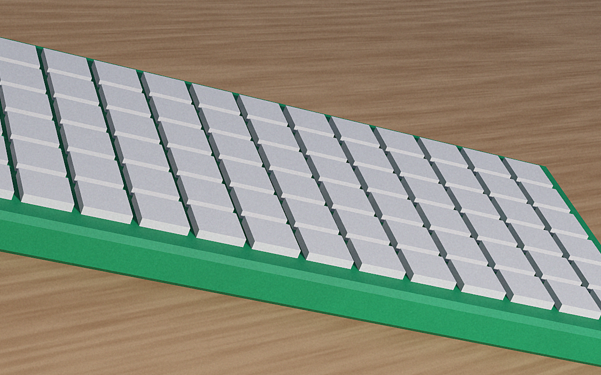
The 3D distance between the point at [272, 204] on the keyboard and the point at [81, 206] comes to 7 cm.
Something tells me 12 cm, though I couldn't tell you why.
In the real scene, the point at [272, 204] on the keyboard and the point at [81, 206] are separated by 7 cm, point to point.
